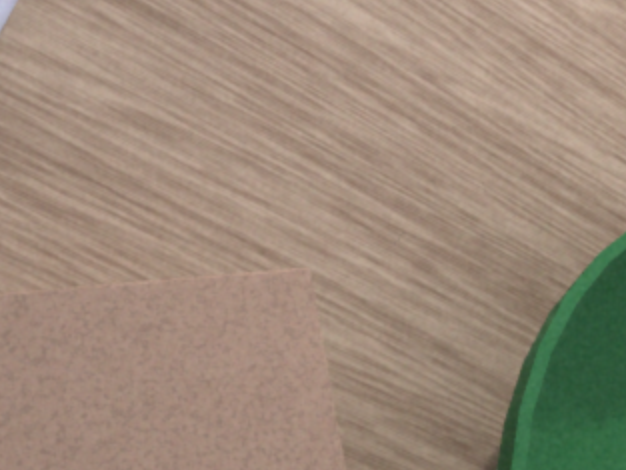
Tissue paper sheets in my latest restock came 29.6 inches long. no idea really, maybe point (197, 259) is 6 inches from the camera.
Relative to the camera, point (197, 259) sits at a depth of 8.8 inches.
